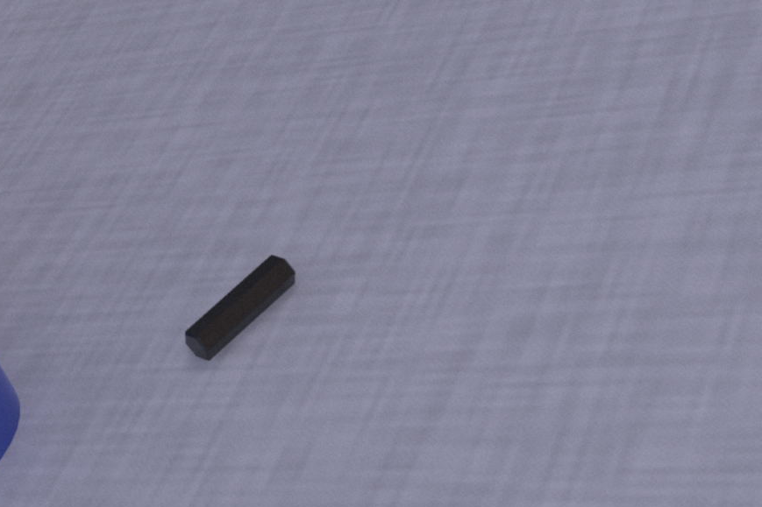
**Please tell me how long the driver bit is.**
3.3 cm

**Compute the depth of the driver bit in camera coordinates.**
47.3 cm

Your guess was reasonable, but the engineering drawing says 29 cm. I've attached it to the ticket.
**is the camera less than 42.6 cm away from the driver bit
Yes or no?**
yes

